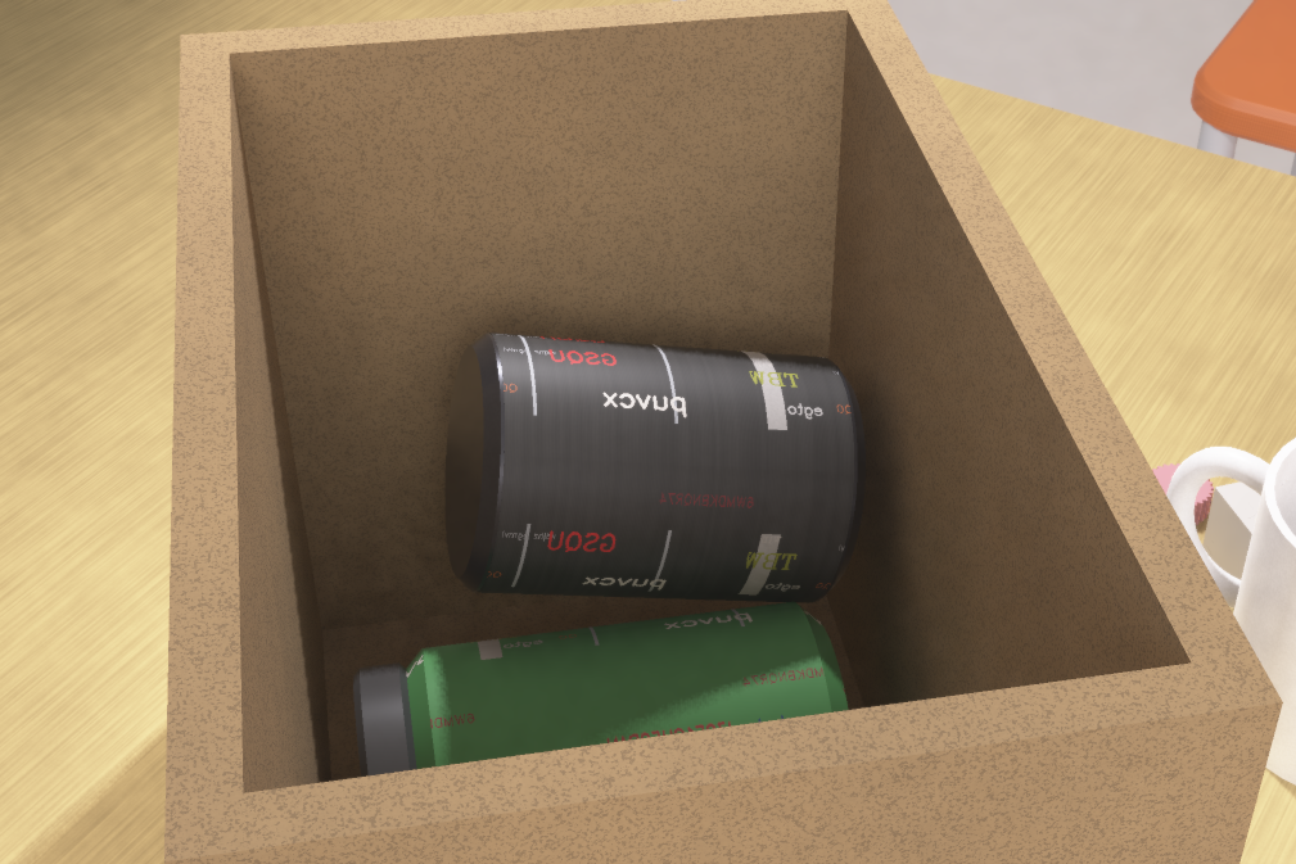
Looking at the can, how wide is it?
7.2 cm
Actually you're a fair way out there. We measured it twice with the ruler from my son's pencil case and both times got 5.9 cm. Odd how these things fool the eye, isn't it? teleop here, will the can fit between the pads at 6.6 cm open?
yes
